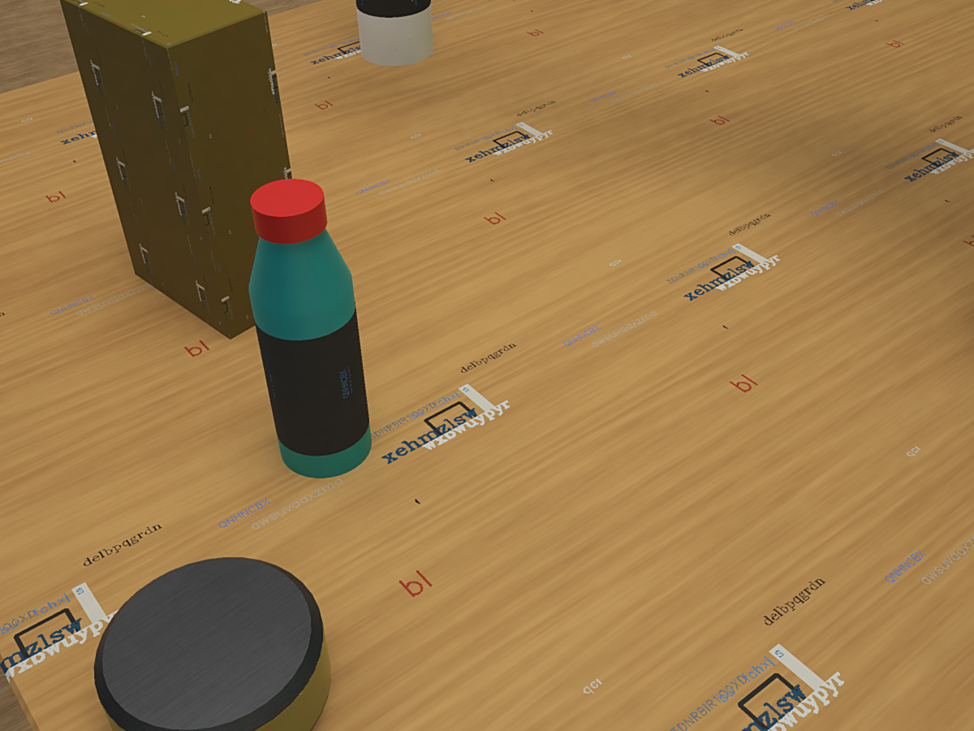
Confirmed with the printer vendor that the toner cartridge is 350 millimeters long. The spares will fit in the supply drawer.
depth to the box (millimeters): 522
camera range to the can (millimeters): 400
